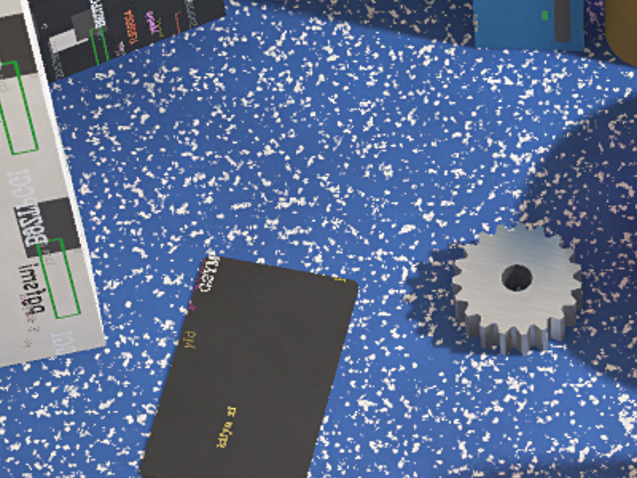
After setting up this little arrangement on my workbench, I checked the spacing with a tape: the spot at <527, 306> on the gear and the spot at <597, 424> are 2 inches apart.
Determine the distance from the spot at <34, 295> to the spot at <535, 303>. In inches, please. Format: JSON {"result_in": 7}
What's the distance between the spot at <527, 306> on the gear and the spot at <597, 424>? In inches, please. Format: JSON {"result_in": 2}
